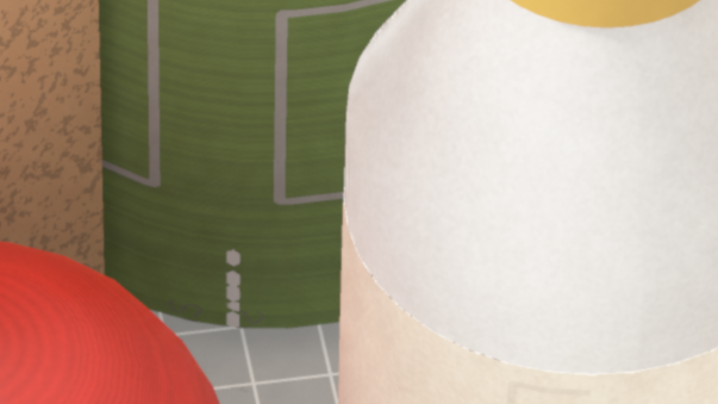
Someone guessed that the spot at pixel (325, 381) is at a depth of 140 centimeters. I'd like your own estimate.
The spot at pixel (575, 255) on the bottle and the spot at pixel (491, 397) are 2.5 centimeters apart.
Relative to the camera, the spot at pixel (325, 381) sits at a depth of 71.6 centimeters.
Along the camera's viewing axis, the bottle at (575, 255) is 59.6 centimeters out.
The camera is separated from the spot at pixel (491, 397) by 61.3 centimeters.
